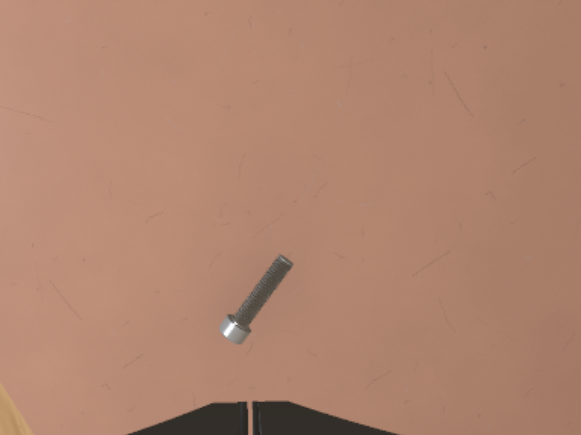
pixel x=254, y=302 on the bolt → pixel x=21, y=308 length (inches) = 4
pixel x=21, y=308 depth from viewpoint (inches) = 10
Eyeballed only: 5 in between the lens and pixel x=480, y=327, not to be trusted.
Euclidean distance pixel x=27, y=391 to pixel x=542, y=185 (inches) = 9
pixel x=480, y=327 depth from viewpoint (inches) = 10
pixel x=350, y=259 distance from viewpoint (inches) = 10
